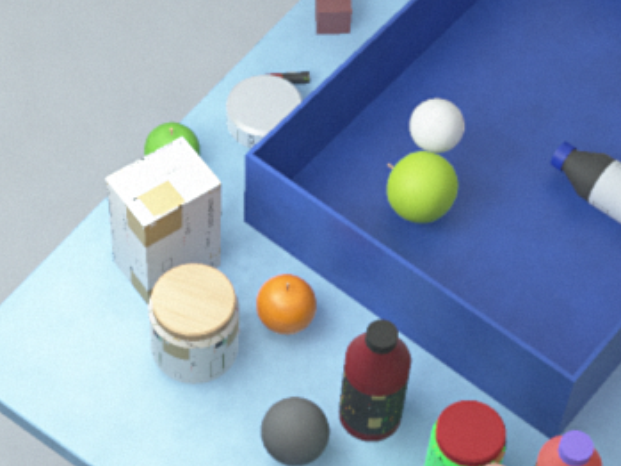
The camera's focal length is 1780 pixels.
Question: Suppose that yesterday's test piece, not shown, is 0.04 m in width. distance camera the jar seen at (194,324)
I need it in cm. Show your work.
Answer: Actual span: about 8.4 cm
Edge pixels: (150, 323), (237, 323)
Span in pixels = 237 - 150 = 87 px
Distance from the camera = focal length * actual span / span in pixels = 1780 * 8.4 / 87 = 171.9 cm
